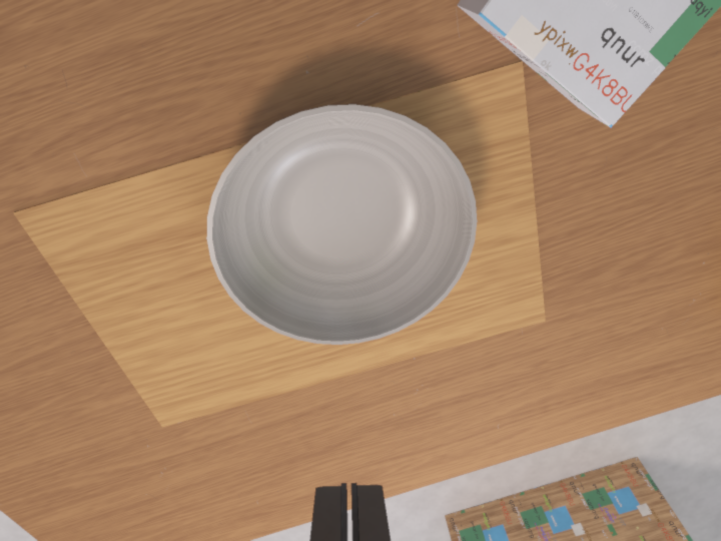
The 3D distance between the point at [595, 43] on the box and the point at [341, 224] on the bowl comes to 17.9 cm.
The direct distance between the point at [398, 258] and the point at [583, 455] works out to 160.6 cm.
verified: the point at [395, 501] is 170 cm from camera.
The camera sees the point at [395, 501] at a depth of 170 cm.
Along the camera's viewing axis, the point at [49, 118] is 30.6 cm out.
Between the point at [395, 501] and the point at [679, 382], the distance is 137.6 cm.
